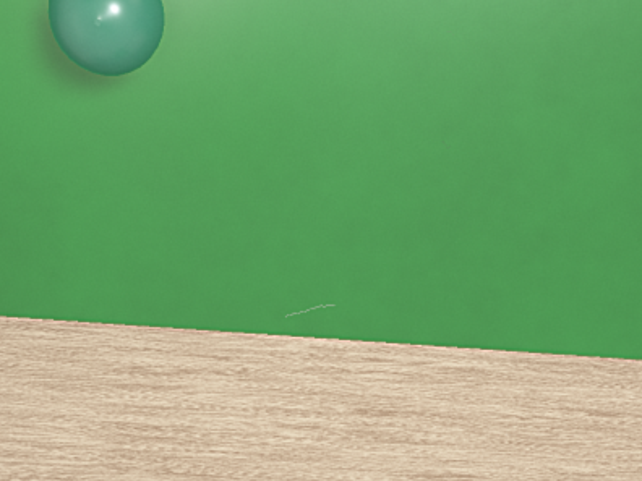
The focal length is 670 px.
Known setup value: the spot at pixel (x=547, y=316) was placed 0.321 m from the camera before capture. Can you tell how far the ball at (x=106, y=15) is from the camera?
0.209 m.
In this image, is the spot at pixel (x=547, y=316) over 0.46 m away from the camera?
Nope.
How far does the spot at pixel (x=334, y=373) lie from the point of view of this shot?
1.283 m.
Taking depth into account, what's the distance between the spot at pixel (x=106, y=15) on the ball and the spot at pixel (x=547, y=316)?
0.231 m.
